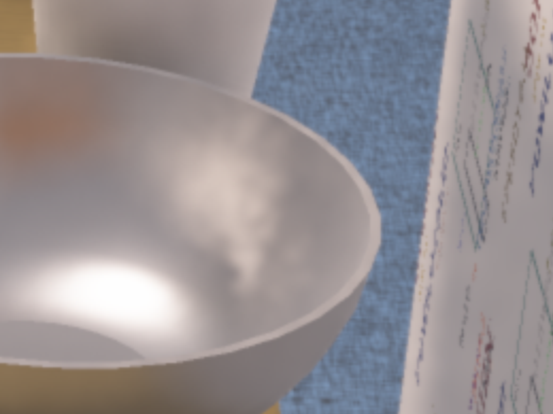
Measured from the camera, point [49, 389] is 39 inches away.
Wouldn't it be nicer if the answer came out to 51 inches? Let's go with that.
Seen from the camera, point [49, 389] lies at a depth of 39 inches.
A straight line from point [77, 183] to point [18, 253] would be 1 inch long.
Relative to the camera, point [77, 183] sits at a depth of 46 inches.
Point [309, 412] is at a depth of 102 inches.
